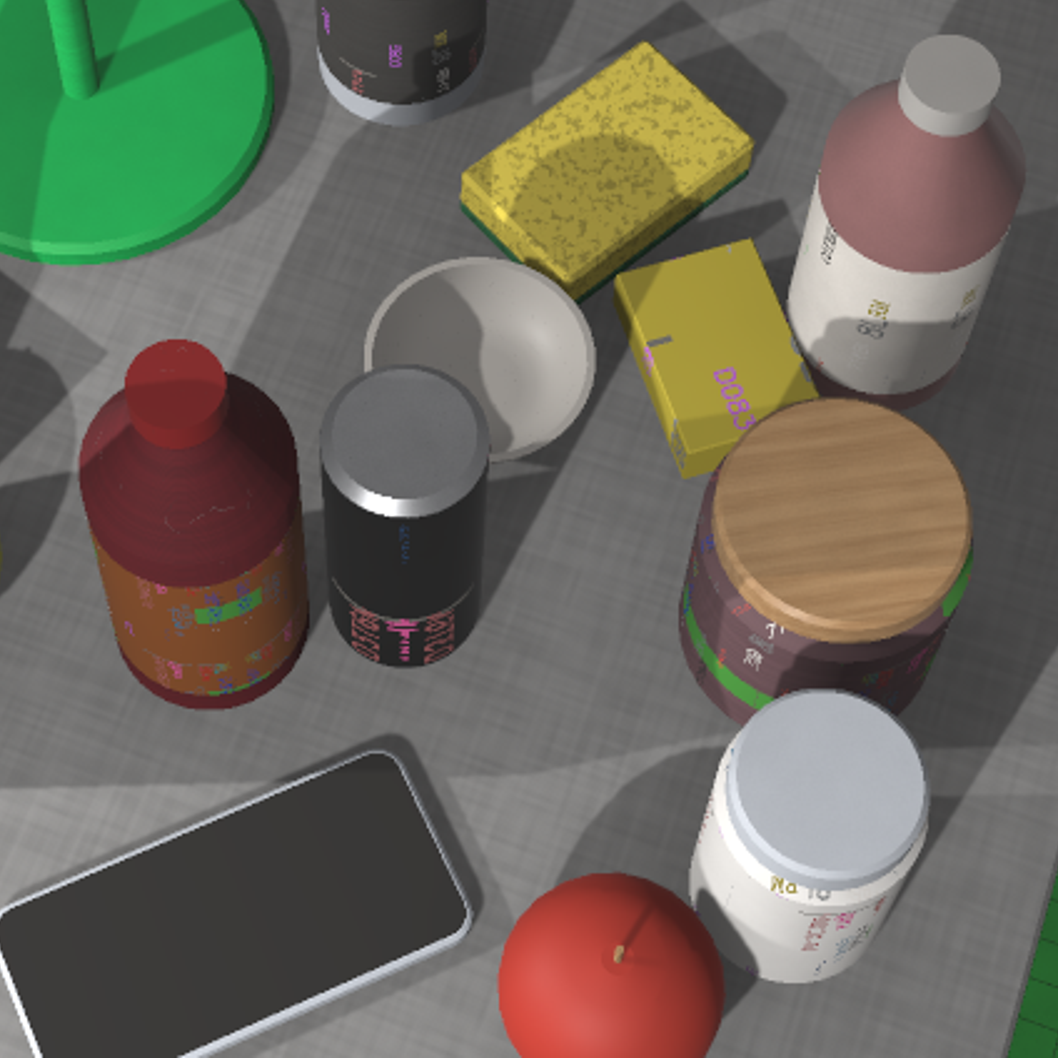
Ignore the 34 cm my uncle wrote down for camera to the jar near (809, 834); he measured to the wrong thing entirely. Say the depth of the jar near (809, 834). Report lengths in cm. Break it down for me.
Real span ≈ 6.2 cm
Endpoints: (713, 787), (901, 881)
Apparent span = sqrt((901 - 713)^2 + (881 - 787)^2) = 210 px
Focal length ≈ 2800 px
Distance from the camera = focal length * real span / apparent span = 2800 * 6.2 / 210 = 82.7 cm
